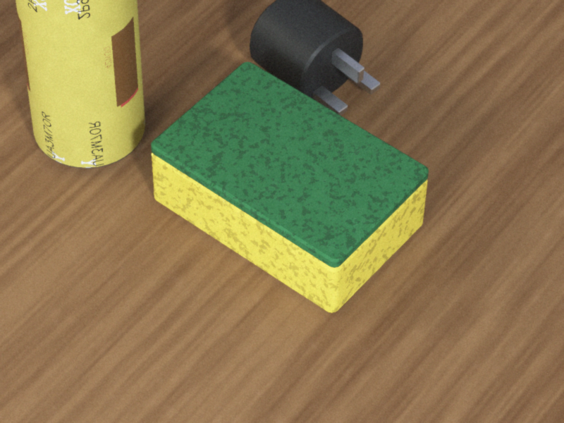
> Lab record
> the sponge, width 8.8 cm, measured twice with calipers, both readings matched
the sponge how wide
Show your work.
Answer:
Actual span ~ 8.8 cm (from the question)
There's nothing to calculate: the width is 8.8 cm.
